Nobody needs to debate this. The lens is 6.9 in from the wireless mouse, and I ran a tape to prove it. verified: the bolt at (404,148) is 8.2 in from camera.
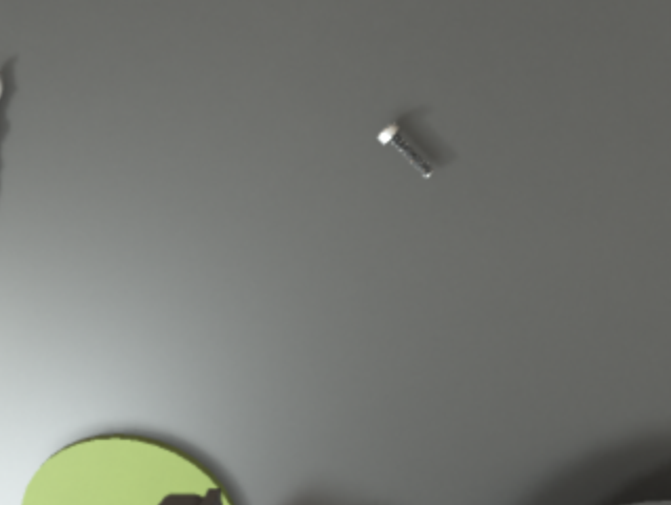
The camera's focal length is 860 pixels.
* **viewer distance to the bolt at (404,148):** 8.2 in.
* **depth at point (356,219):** 8.7 in.
